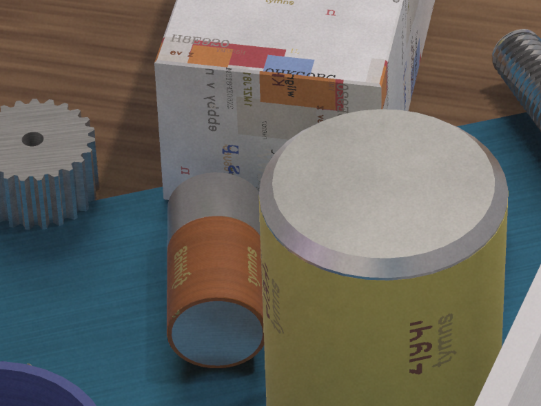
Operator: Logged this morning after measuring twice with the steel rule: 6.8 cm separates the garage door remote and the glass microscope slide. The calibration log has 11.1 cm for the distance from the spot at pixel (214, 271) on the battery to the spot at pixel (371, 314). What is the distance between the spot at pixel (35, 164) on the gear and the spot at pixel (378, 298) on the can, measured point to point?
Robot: Roughly 20.1 cm.
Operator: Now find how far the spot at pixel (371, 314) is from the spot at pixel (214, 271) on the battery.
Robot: 11.1 cm.
